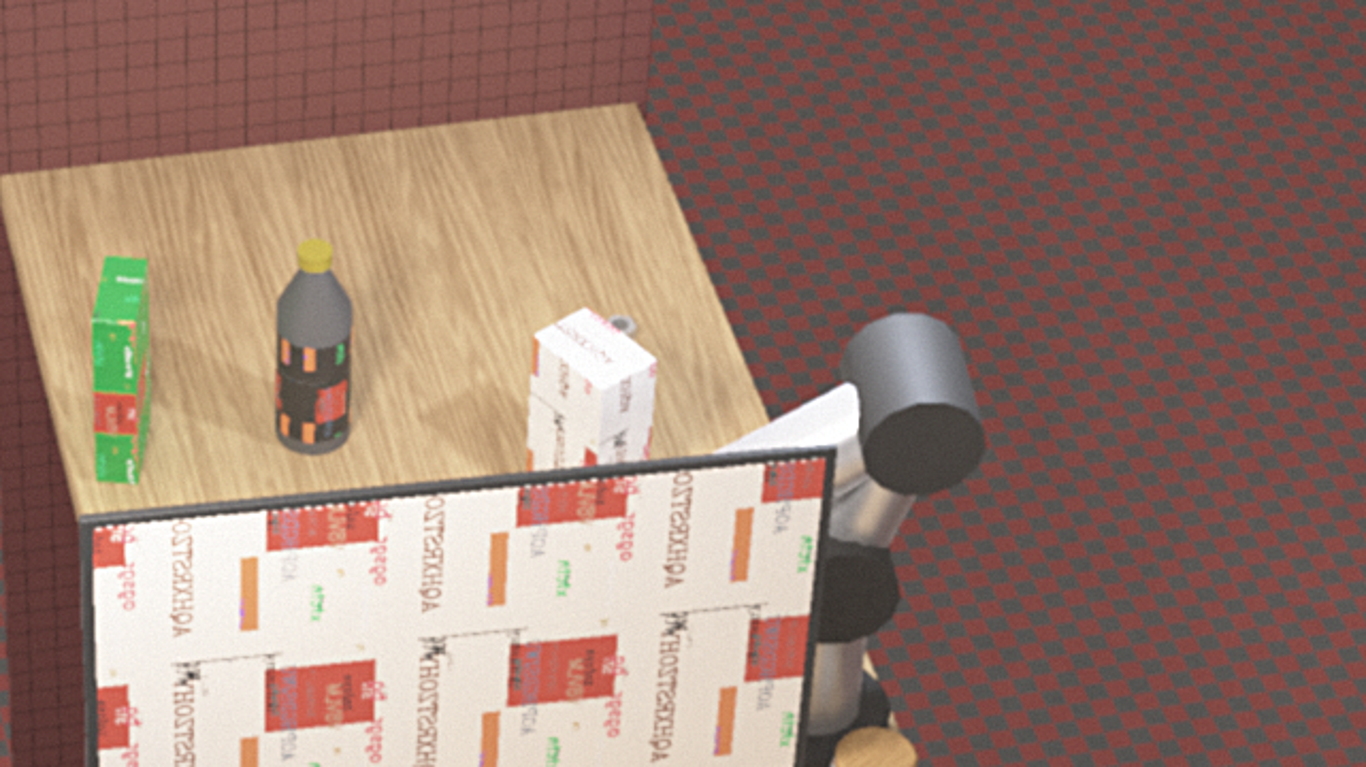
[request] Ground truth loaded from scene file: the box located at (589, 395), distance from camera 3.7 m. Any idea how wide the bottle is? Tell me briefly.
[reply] 0.06 m wide.
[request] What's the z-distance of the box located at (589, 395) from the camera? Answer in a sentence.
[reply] The answer is 3.7 m.
